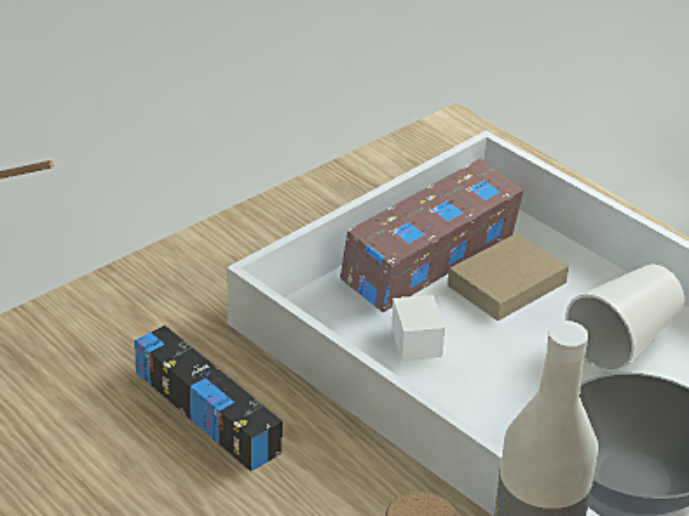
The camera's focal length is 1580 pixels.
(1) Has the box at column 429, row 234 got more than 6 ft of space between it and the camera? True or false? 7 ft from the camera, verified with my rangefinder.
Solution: True
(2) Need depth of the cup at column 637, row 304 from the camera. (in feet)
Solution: 7 ft
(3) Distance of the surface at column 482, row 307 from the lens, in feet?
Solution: 7 ft
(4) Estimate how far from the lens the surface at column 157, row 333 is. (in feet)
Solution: 7 ft
